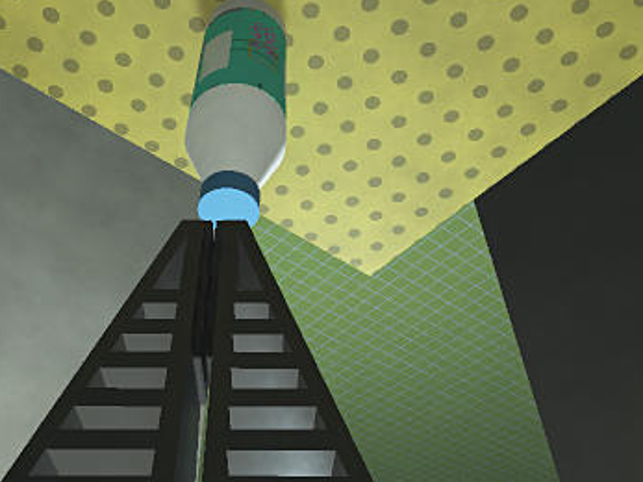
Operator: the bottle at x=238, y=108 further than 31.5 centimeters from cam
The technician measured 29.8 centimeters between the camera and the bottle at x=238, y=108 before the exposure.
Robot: No.
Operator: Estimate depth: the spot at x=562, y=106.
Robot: 44.6 centimeters.
